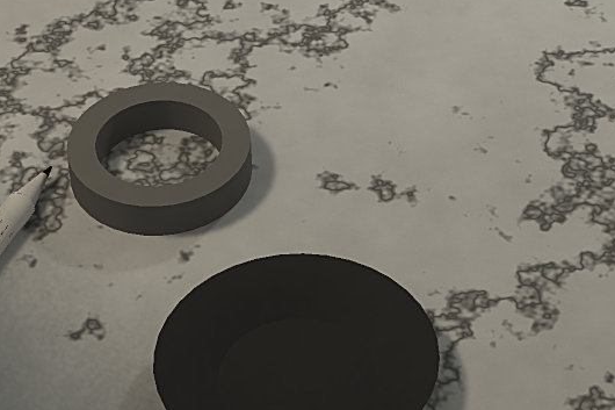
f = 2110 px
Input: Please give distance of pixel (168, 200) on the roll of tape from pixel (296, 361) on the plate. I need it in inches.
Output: 5.2 in
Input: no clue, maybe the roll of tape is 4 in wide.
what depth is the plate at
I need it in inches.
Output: 45.6 in
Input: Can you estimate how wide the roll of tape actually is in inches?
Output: 4.3 in
